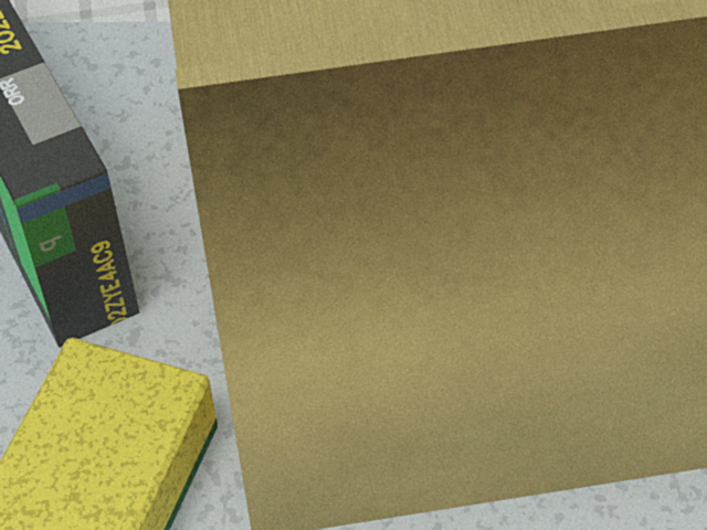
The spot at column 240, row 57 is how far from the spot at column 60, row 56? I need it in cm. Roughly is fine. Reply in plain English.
In the real scene, the spot at column 60, row 56 and the spot at column 240, row 57 are separated by 37 centimetres, point to point.
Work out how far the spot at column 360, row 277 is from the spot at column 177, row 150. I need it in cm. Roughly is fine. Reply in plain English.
In the real scene, the spot at column 360, row 277 and the spot at column 177, row 150 are separated by 26 centimetres, point to point.
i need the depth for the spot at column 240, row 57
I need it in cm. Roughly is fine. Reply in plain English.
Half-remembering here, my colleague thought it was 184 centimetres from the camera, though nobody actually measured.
In camera coordinates, the spot at column 240, row 57 has a depth of 43 centimetres.
